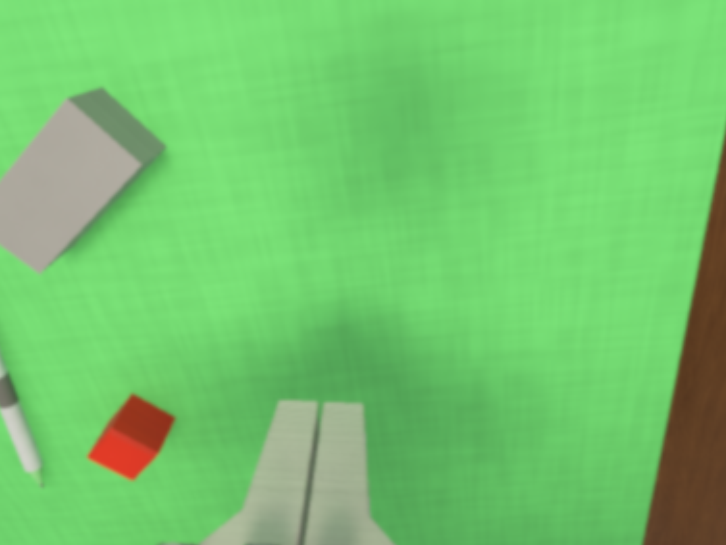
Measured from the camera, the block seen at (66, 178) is 0.149 metres away.
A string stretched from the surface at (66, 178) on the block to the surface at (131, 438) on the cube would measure 0.114 metres.
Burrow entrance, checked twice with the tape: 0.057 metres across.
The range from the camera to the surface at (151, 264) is 0.189 metres.
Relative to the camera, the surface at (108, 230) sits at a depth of 0.181 metres.
